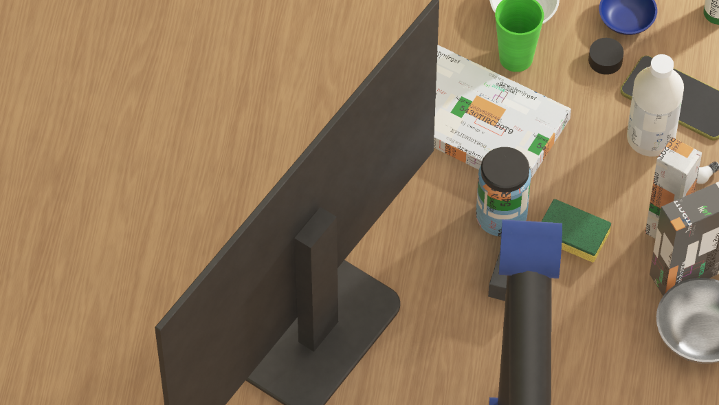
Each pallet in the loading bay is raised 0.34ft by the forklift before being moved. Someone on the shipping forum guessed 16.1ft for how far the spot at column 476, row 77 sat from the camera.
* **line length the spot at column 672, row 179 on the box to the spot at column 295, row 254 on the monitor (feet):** 1.7
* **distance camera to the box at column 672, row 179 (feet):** 12.6
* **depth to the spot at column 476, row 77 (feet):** 13.4
